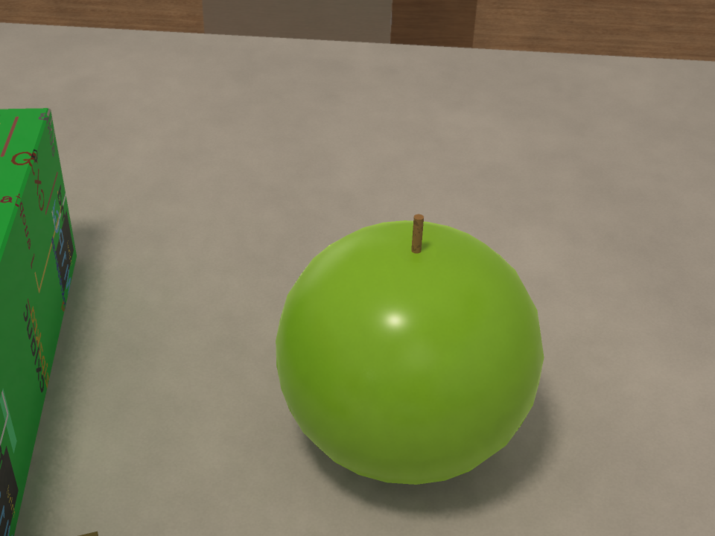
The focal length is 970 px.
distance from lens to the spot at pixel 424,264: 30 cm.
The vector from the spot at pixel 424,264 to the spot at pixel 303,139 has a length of 24.6 cm.
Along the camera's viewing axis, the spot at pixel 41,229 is 36.8 cm out.
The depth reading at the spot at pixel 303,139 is 53.1 cm.
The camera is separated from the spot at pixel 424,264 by 30 cm.
